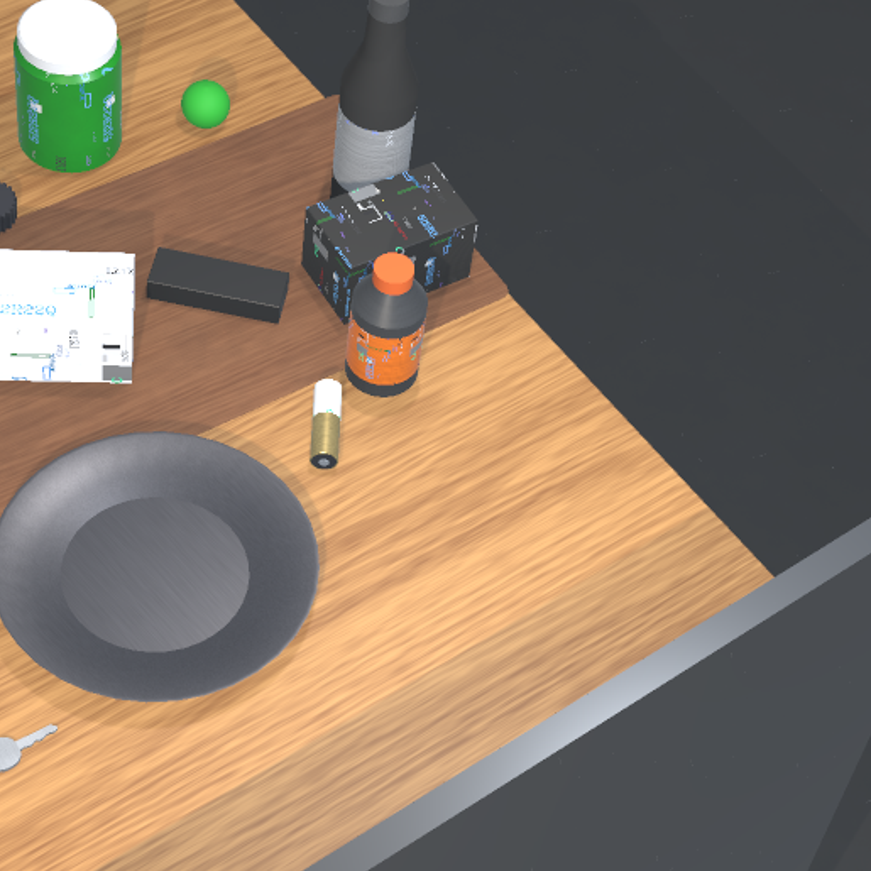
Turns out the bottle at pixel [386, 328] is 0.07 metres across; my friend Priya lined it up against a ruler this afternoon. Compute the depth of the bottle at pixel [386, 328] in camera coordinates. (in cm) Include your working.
Physical span = 7.0 cm (as stated)
Endpoints: (350, 320), (423, 329)
Span in pixels = √((423 - 350)² + (329 - 320)²) = 74 px
Focal length ≈ 2440 px
Distance from the camera = focal length · physical span / span in pixels = 2440 · 7.0 / 74 = 230.8 cm
